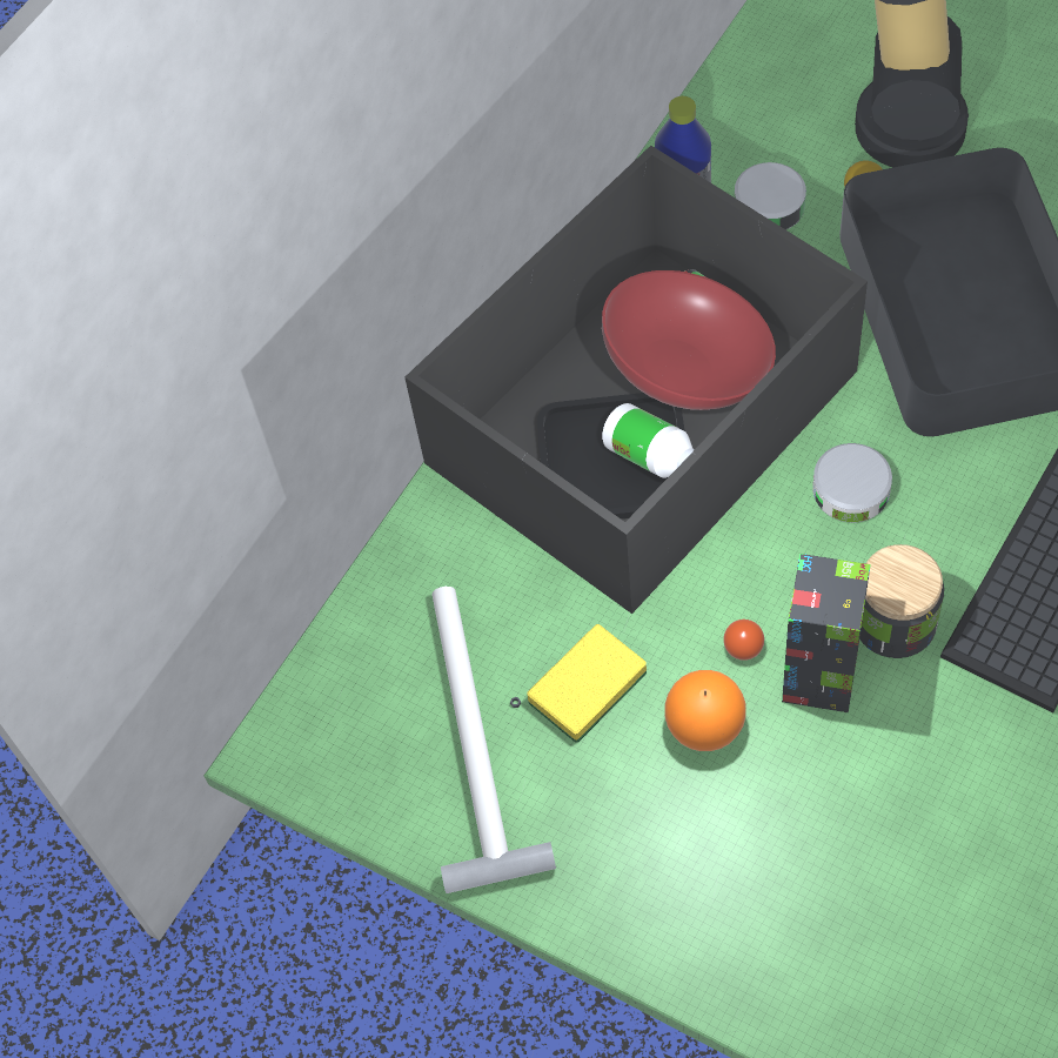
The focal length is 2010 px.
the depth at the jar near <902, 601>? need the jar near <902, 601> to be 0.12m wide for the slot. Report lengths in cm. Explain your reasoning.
True size ≈ 7.6 cm
Endpoints: (866, 598), (940, 605)
Size in pixels = √((940 - 866)² + (605 - 598)²) = 74 px
Distance from the camera = focal length × true size / size in pixels = 2010 × 7.6 / 74 = 206.4 cm
